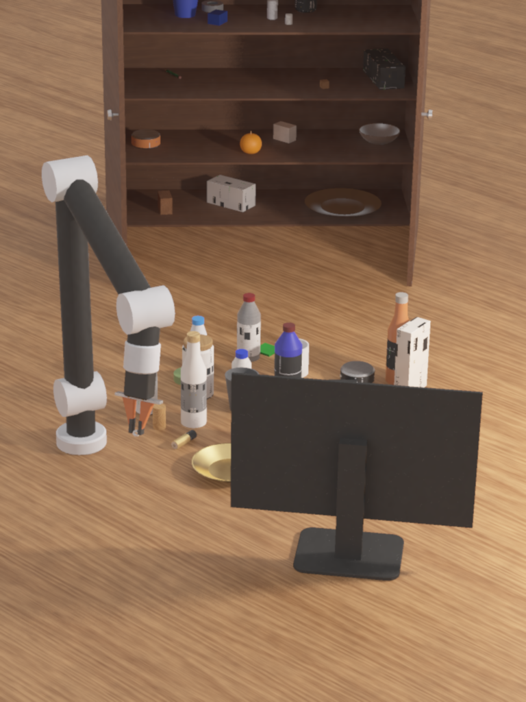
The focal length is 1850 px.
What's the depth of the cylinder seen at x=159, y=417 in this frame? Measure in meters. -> ~4.31 m
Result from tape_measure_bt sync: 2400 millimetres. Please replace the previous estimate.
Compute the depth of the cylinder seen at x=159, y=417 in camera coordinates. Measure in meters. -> 2.4 m
